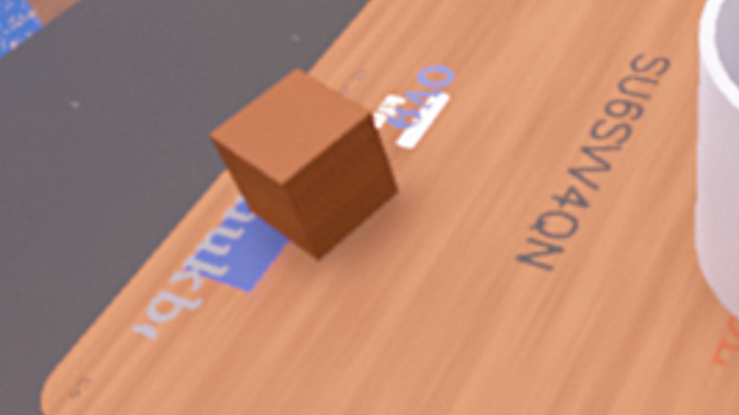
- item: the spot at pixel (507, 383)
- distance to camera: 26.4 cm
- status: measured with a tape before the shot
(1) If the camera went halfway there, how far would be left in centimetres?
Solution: 13.2 cm
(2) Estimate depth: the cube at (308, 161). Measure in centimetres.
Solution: approximately 29.1 cm
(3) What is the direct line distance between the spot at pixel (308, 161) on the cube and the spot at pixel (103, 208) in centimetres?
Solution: approximately 10.3 cm
